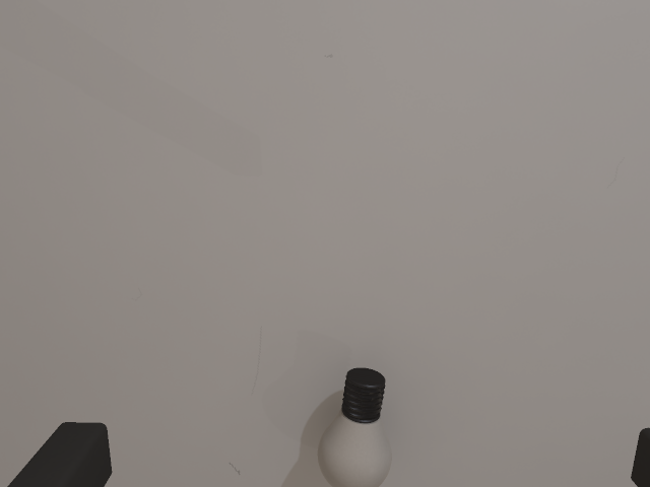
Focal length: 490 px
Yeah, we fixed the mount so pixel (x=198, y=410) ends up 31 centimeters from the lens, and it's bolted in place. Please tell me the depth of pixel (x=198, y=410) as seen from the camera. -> 31 centimeters
